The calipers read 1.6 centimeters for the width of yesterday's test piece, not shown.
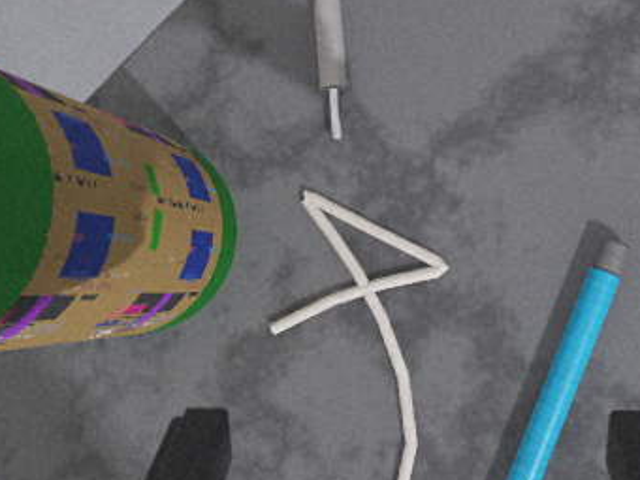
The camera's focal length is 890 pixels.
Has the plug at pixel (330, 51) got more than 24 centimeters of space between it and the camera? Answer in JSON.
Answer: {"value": true}
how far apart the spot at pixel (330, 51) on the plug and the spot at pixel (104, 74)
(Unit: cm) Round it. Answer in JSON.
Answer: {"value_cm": 104}
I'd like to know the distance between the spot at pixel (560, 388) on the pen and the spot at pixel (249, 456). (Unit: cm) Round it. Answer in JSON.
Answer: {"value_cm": 11}
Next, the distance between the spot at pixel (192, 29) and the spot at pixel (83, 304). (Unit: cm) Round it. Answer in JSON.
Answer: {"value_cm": 13}
